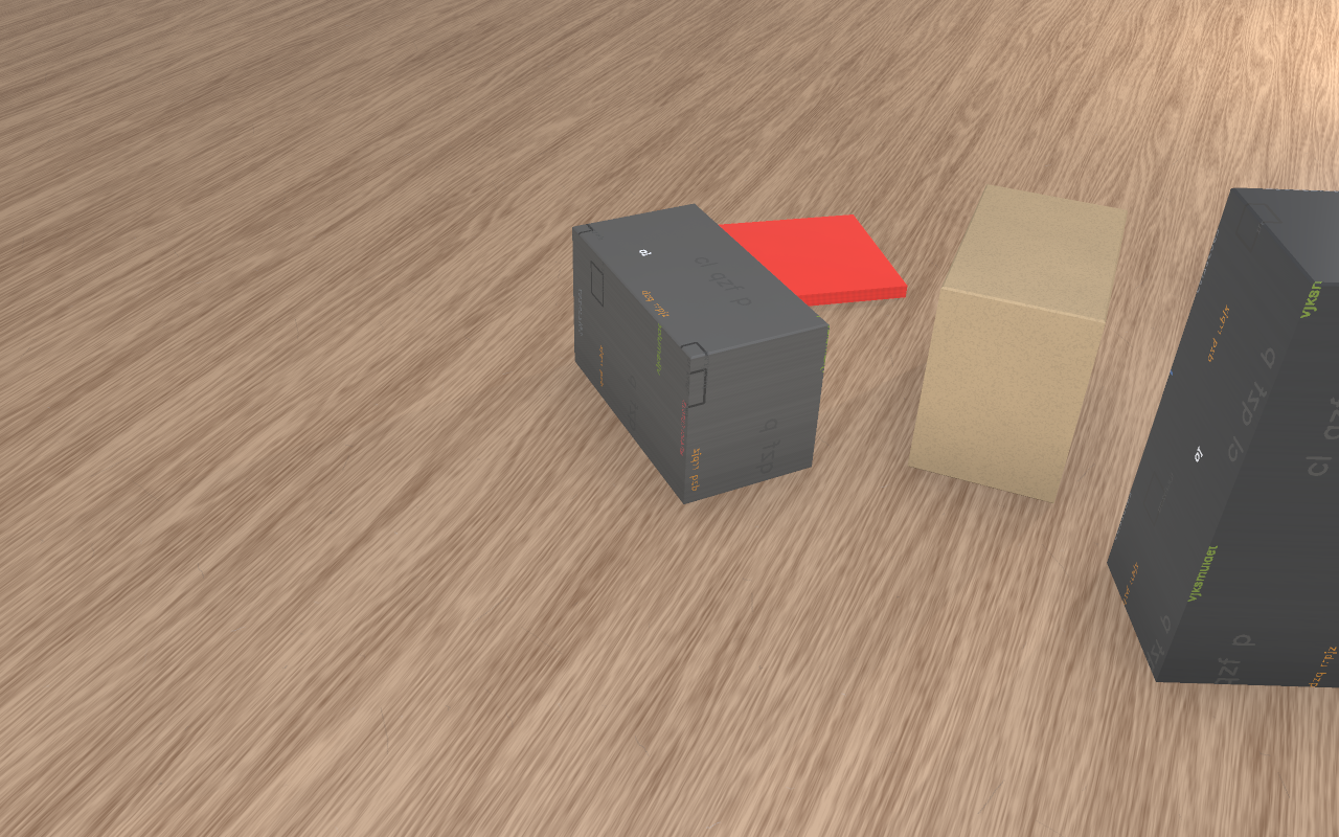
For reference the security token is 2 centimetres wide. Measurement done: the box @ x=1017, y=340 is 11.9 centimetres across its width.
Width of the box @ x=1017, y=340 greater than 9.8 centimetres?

Yes

